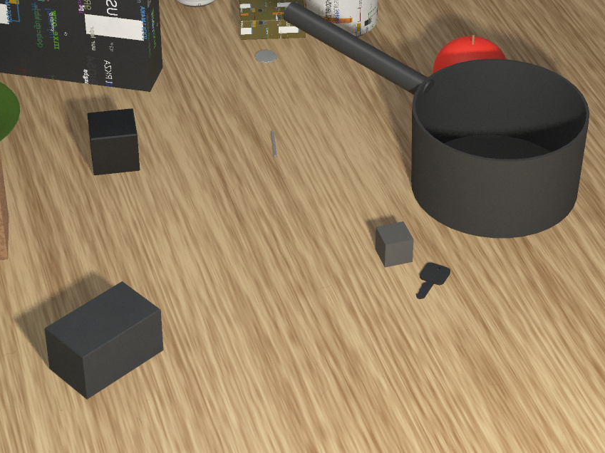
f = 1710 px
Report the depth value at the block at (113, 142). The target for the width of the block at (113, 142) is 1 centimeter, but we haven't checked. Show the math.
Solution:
Real size ≈ 4.7 cm
Endpoints: (90, 144), (136, 139)
Size in the image = √((136 - 90)² + (144 - 139)²) = 46 px
Distance = focal length × real size / size in the image = 1710 × 4.7 / 46 = 174.7 cm
